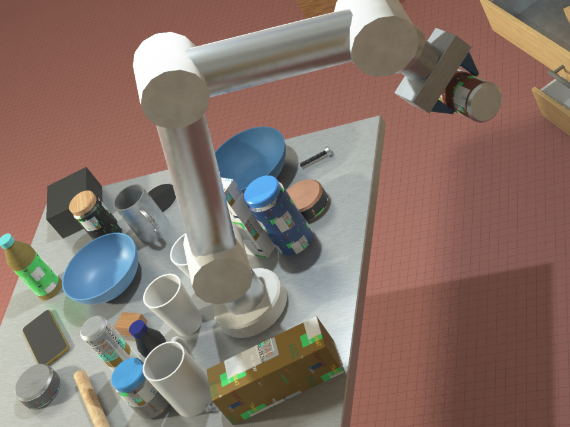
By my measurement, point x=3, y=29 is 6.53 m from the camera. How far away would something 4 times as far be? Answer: 26.12 m
